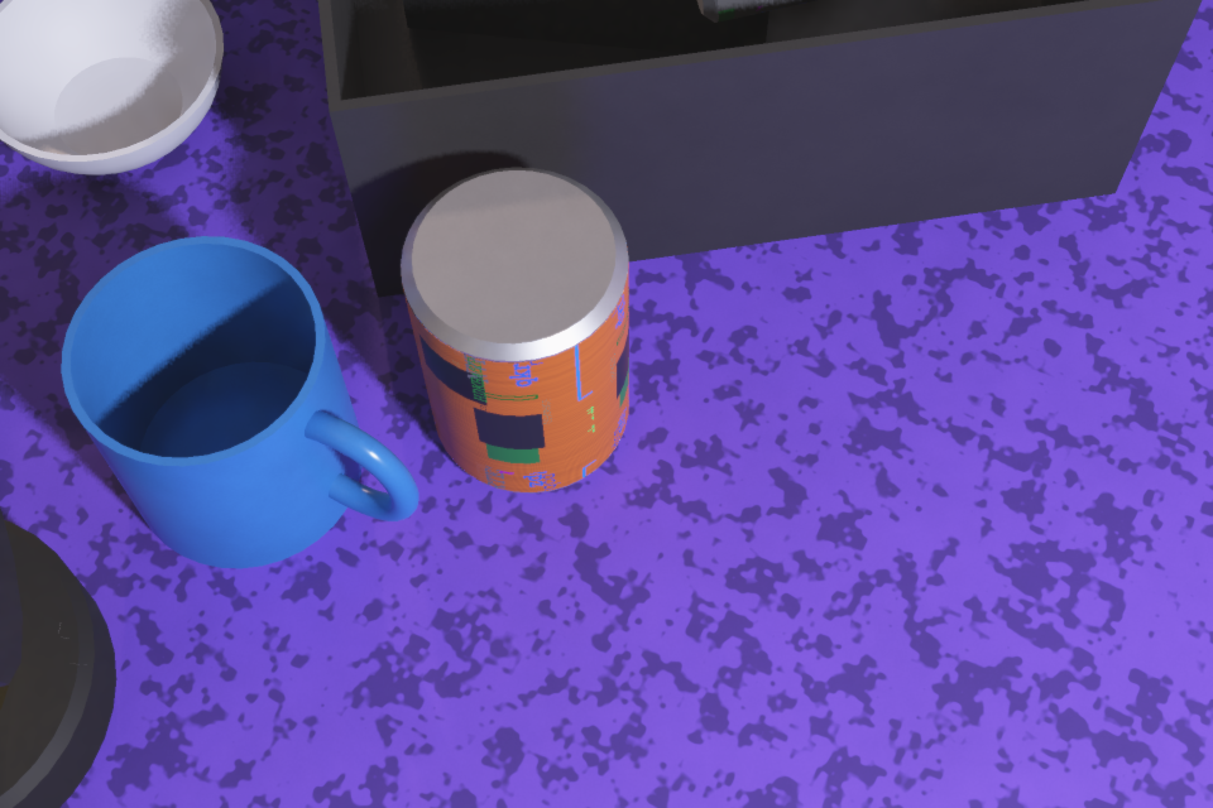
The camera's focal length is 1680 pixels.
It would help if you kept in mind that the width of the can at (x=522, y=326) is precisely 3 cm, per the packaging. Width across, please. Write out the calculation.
Actual span = 3.0 cm (your figure)
There's nothing to calculate: the width is 3.0 cm.
